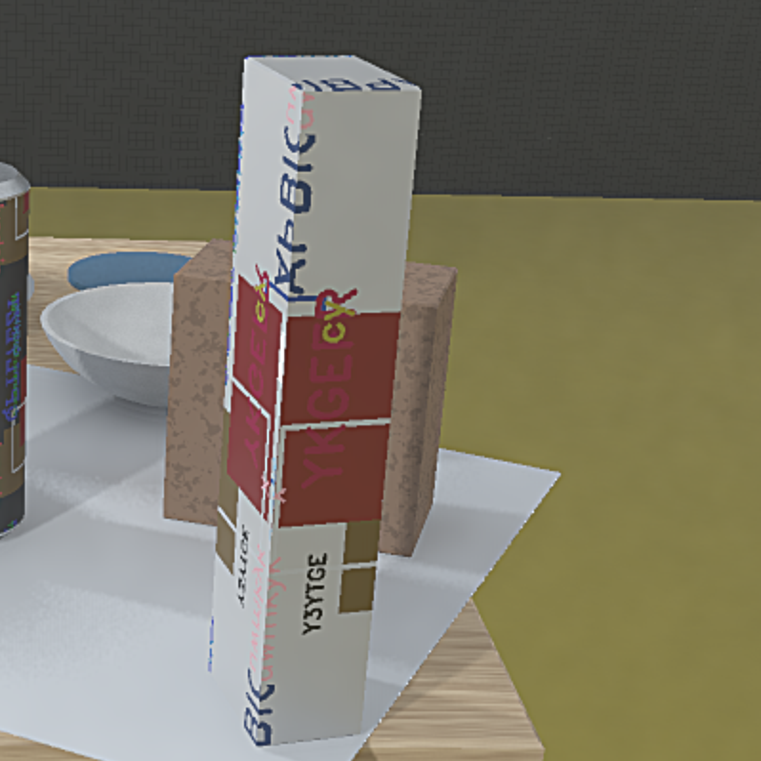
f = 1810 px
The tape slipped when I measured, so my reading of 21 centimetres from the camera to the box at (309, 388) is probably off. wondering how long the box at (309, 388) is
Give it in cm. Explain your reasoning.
Distance from the camera ≈ 51.8 cm
Edge pixels: (293, 741), (334, 55)
Apparent size = √((334 - 293)² + (741 - 55)²) = 687 px
Physical size = distance from the camera · apparent size / focal length = 51.8 · 687 / 1810 = 19.7 cm
